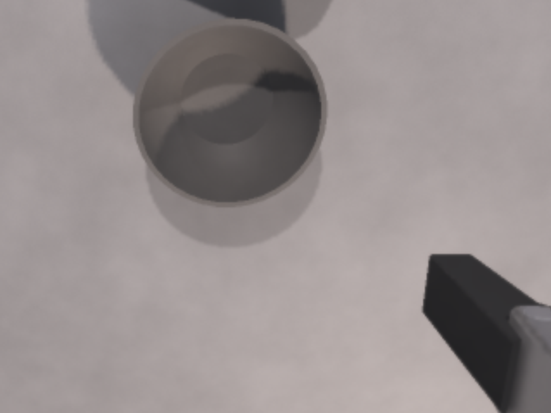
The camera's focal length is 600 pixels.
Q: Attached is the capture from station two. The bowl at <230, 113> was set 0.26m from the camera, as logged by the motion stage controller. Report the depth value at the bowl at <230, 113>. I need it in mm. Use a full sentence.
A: In camera coordinates, the bowl at <230, 113> has a depth of 260mm.
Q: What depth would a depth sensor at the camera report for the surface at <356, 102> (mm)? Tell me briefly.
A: The camera depth at the surface at <356, 102> is 268mm.
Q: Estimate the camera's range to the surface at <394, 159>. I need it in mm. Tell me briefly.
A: The depth of the surface at <394, 159> is 282mm.
